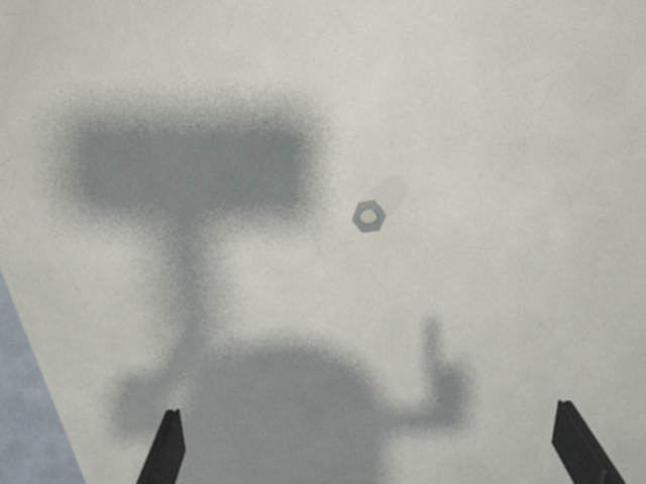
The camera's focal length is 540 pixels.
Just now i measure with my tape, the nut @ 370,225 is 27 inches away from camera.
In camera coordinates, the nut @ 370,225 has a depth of 27 inches.
